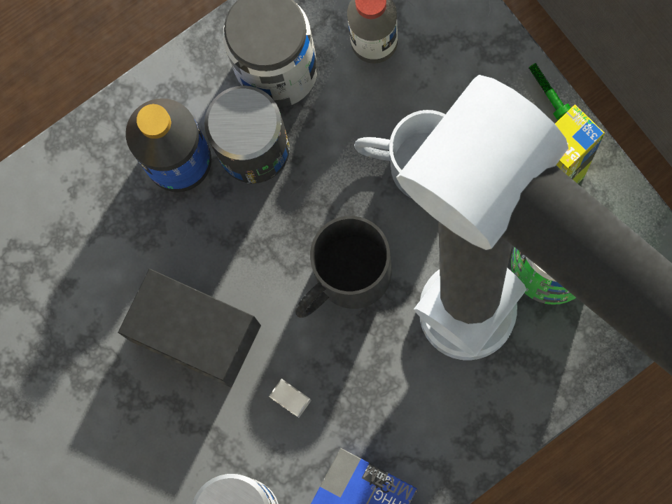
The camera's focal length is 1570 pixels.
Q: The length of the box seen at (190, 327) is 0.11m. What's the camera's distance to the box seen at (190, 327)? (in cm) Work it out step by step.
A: Real span = 11.0 cm (your figure)
Edge pixels: (133, 301), (247, 354)
Span in the image = √((247 − 133)² + (354 − 301)²) = 126 px
Depth = focal length × real span ÷ span in the image = 1570 × 11.0 ÷ 126 = 137.1 cm
